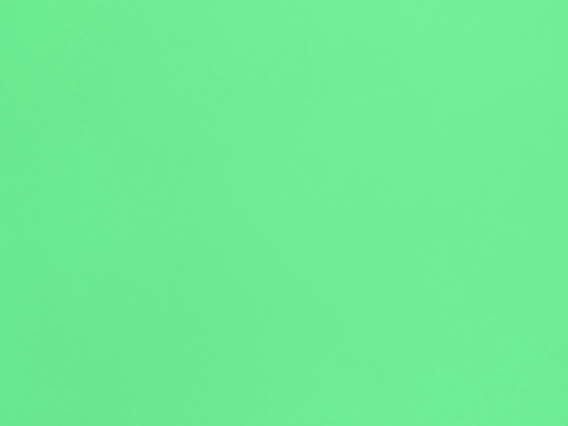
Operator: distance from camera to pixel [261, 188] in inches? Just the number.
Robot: 4.5
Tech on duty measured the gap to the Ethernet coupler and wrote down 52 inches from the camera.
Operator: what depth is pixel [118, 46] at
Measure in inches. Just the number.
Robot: 4.7
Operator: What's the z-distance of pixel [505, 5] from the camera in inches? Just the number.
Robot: 4.4
